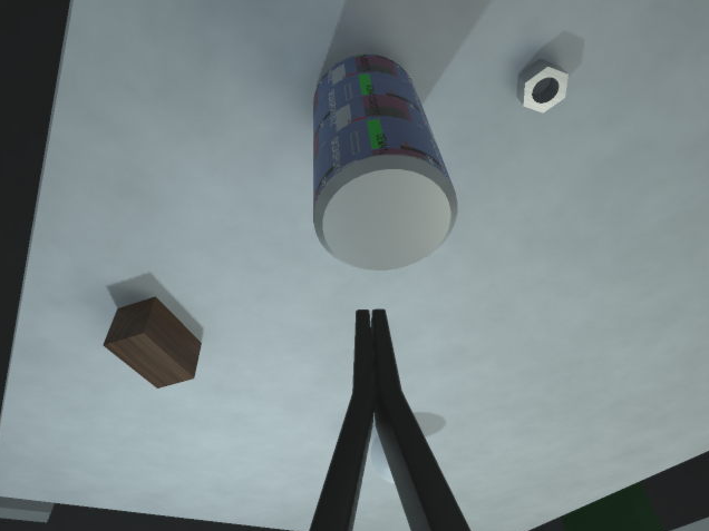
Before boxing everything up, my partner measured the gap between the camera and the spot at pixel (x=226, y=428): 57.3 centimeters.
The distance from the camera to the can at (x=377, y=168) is 19.1 centimeters.
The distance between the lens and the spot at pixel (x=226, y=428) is 57.3 centimeters.
